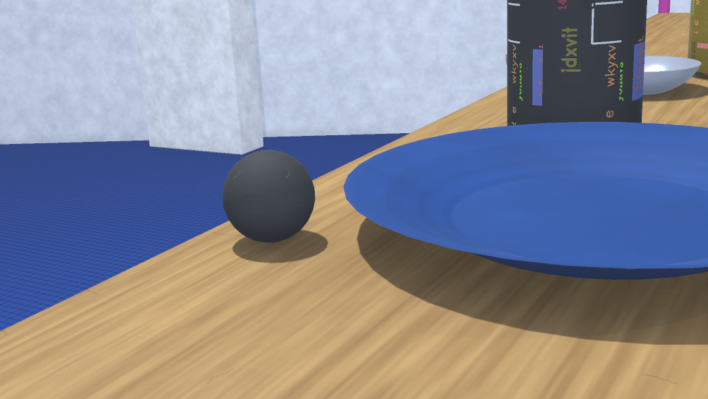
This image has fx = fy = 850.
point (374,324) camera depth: 28.4 cm
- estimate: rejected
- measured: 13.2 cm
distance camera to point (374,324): 13.2 cm
